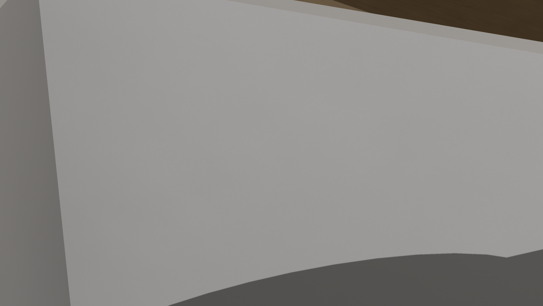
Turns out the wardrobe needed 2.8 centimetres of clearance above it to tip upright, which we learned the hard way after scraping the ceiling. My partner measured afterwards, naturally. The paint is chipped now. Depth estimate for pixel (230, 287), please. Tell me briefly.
Depth: 42.5 centimetres.
